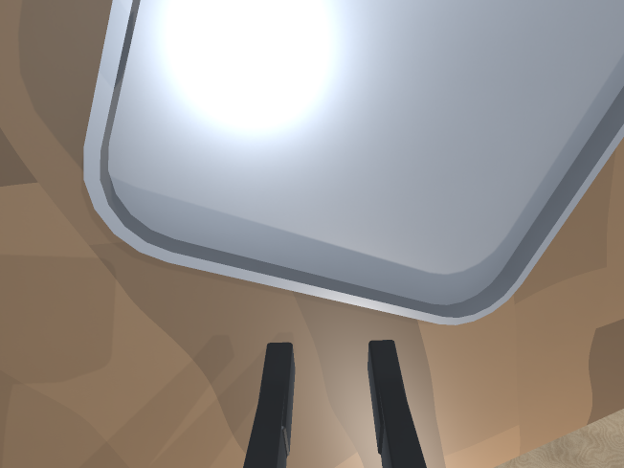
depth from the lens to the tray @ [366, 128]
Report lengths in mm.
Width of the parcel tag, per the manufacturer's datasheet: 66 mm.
145 mm

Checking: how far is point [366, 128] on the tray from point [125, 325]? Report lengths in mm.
128 mm

